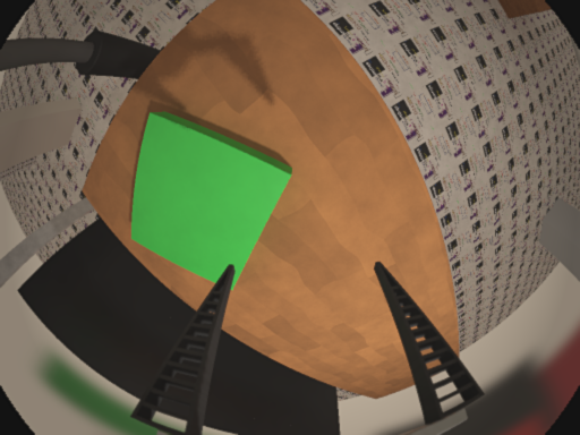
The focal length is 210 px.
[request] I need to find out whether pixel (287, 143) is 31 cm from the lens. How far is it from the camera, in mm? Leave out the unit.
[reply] 264
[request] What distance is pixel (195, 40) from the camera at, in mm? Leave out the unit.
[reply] 194
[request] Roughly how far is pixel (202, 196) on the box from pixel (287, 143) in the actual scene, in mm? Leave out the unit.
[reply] 133
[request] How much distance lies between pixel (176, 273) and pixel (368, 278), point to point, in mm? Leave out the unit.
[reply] 387
